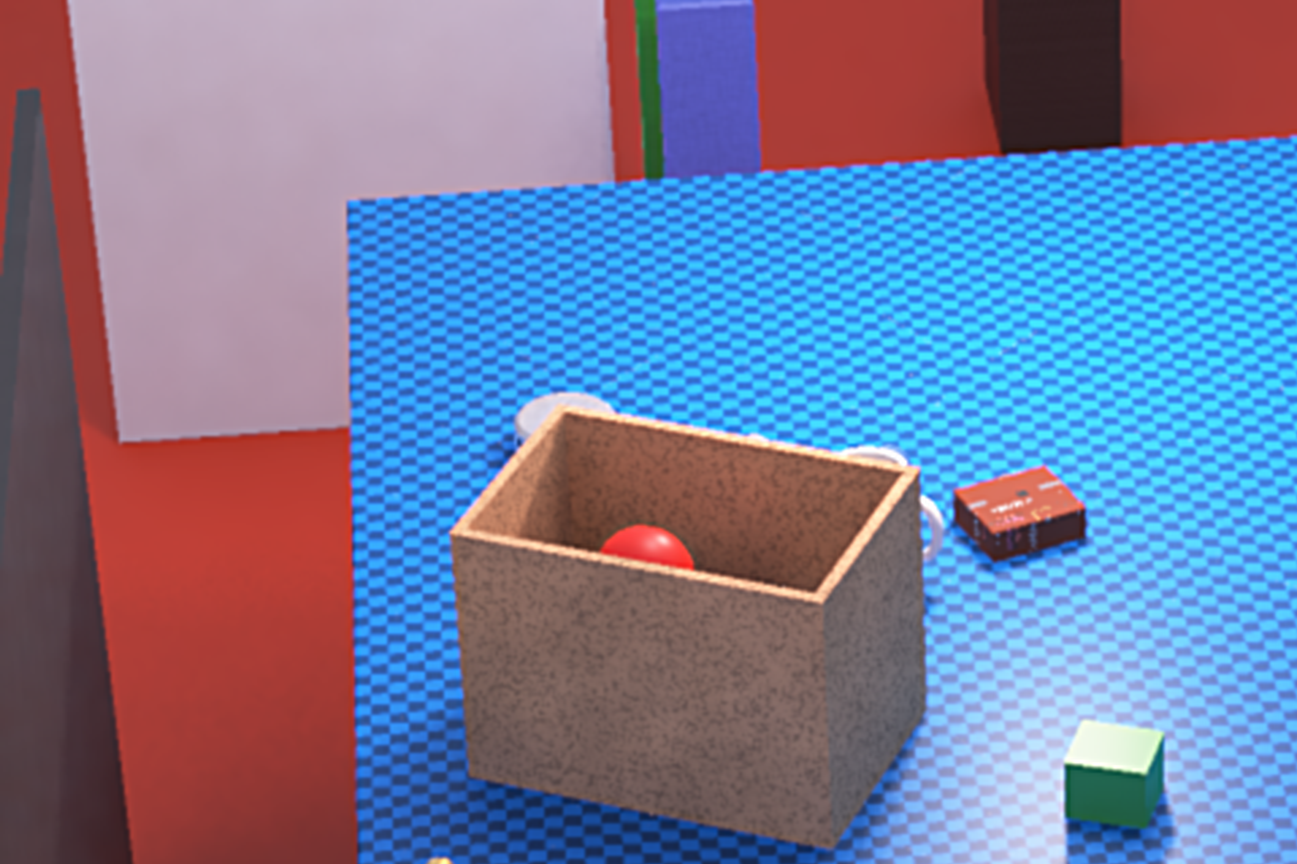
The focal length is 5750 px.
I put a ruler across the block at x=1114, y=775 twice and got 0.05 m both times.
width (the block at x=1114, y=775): 0.05 m
